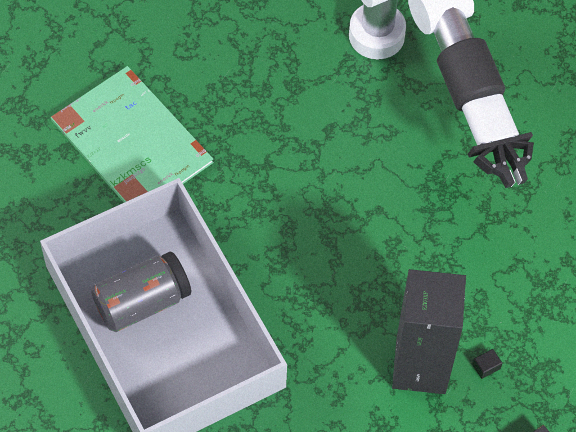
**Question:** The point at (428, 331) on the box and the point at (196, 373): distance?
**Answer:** 34 cm

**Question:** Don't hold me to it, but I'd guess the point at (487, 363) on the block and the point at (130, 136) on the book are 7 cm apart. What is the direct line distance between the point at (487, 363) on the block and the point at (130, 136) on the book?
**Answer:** 58 cm

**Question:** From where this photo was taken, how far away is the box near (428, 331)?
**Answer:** 204 cm

